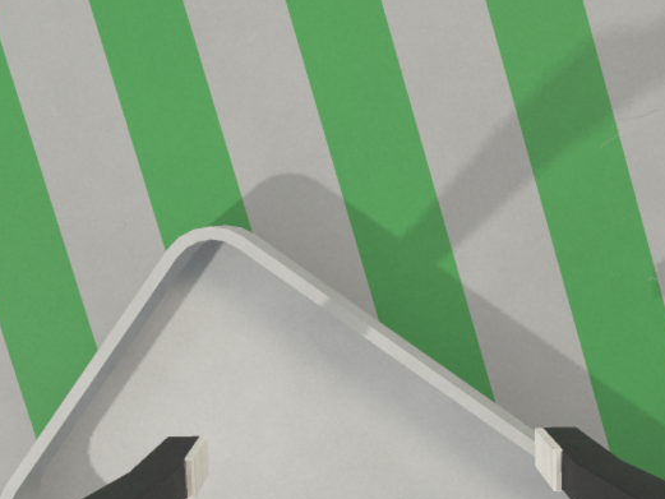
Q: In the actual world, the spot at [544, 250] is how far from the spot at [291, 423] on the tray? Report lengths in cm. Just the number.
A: 10
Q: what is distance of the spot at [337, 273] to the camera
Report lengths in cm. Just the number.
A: 19
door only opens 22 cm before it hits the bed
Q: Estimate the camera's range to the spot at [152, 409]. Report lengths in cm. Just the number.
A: 20
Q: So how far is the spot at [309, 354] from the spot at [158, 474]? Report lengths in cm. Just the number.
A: 7
